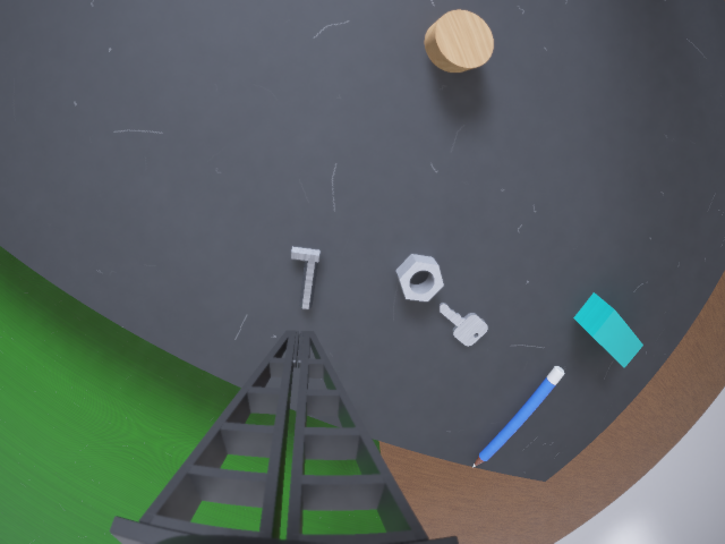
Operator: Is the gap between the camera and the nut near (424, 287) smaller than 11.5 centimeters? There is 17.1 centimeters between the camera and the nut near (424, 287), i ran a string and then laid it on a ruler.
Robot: No.
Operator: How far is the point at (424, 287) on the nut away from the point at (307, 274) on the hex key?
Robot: 5.7 centimeters.
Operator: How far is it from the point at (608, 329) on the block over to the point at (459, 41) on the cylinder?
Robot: 17.8 centimeters.
